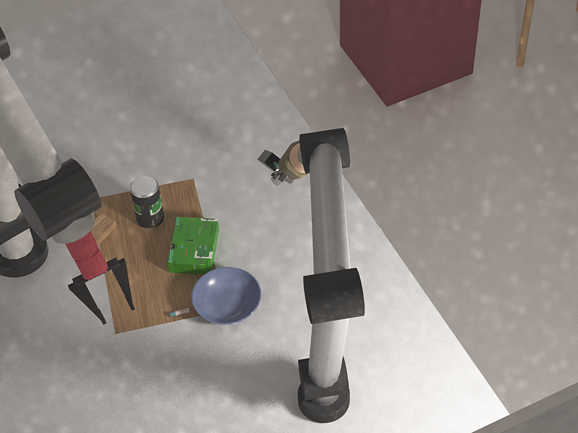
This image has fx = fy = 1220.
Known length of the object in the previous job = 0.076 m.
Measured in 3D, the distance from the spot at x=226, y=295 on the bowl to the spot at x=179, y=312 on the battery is 0.1 m.
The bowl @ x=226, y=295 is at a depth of 2.7 m.
